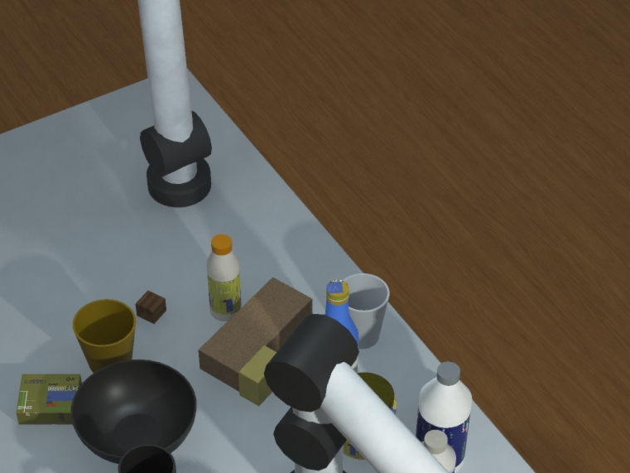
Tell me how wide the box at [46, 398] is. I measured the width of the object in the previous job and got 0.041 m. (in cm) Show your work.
Distance ≈ 213.7 cm
Opposite edges: (18, 398), (72, 398)
Size in the image = 72 − 18 = 54 px
Focal length ≈ 1520 px
Physical size = distance × size in the image ÷ focal length = 213.7 × 54 ÷ 1520 = 7.6 cm
